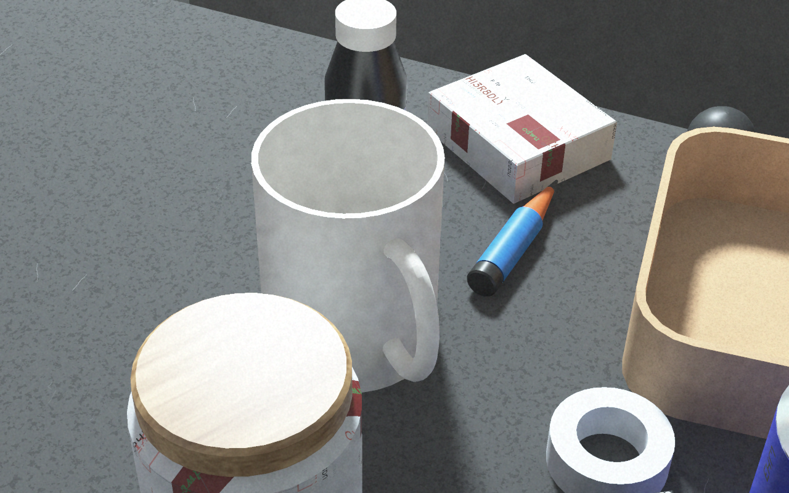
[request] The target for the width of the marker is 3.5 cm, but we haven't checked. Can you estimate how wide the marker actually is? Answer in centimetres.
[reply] The physical width of the marker comes out to 1.7 cm.
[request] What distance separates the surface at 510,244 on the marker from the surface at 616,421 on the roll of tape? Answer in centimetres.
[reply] From the surface at 510,244 on the marker to the surface at 616,421 on the roll of tape it is 12.2 cm.
